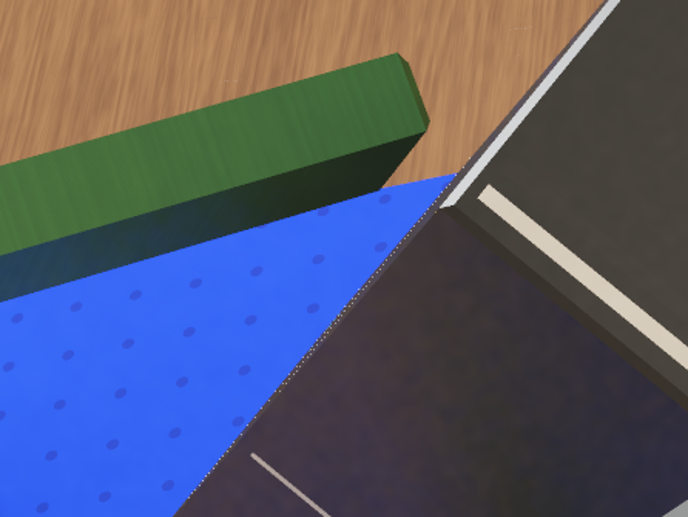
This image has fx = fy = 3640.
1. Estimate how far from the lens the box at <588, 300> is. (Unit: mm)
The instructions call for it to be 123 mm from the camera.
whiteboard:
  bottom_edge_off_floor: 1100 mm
321 mm.
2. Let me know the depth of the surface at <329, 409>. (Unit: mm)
Somewhere near 382 mm.
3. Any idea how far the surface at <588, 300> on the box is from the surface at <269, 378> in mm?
The distance is about 567 mm.
